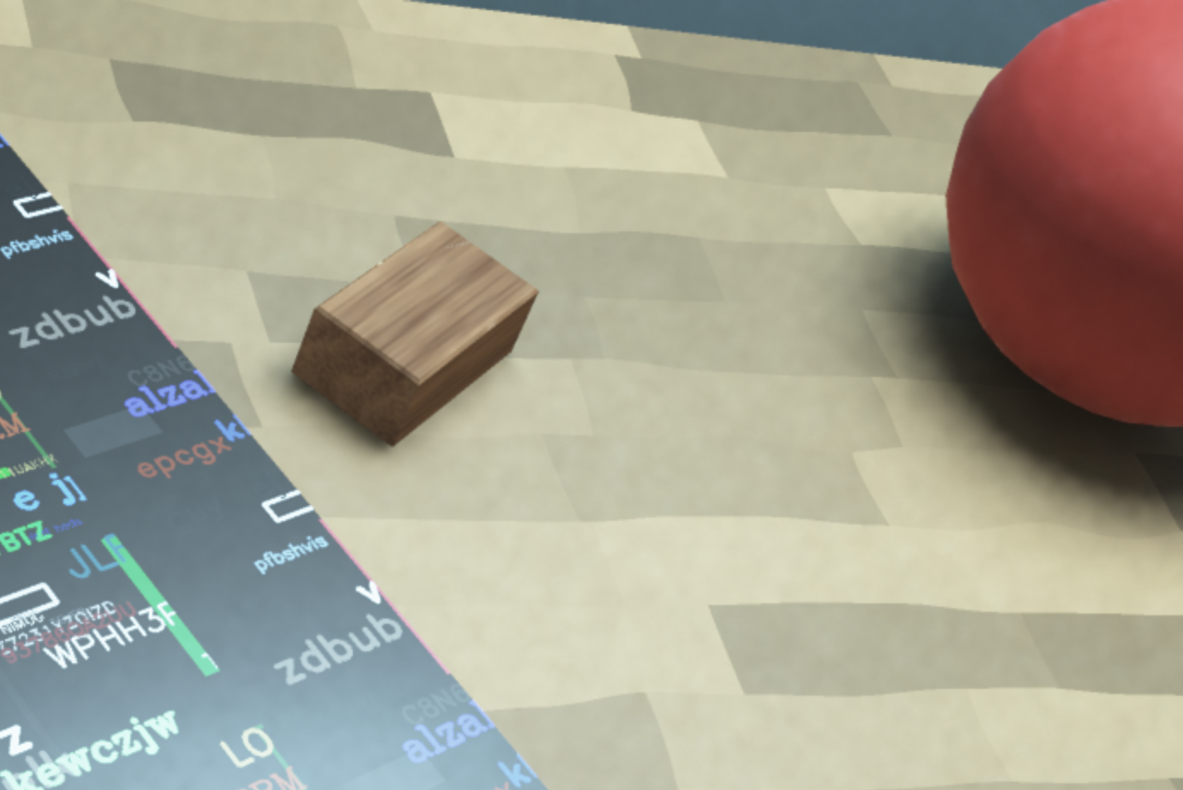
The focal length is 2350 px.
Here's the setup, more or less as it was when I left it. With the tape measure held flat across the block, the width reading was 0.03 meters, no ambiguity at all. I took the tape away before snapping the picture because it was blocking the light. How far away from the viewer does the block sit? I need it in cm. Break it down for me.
Real span = 3.0 cm (given)
Edges: (366, 271), (462, 390)
Span in pixels = √((462 - 366)² + (390 - 271)²) = 153 px
Depth = focal length × real span / span in pixels = 2350 × 3.0 / 153 = 46.1 cm
